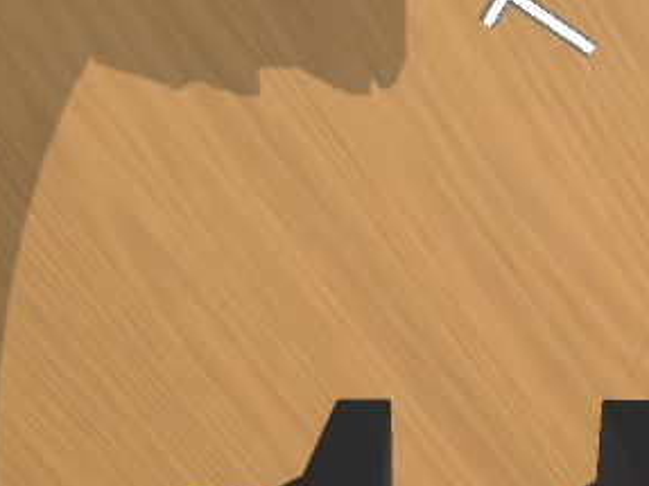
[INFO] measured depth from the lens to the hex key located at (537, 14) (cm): 32.9
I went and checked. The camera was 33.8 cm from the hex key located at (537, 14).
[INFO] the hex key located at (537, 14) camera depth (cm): 33.8
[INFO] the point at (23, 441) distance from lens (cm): 43.5
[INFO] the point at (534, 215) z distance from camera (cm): 36.7
